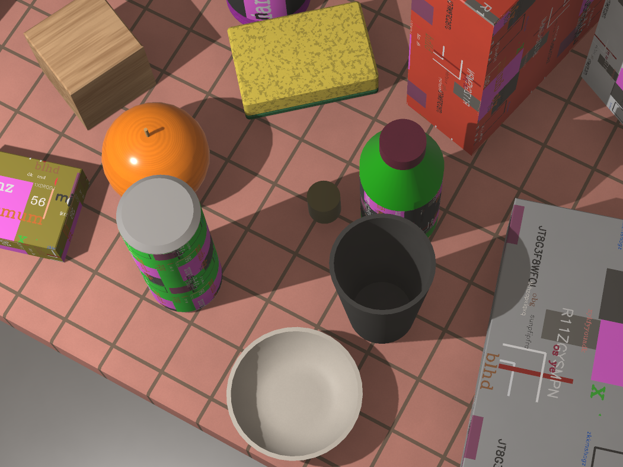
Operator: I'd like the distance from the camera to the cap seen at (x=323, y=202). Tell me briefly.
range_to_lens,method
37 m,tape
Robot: Roughly 37.2 in. The 37 m figure must have the wrong number or unit.
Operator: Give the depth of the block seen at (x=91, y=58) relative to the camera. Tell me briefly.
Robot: 37.4 in.
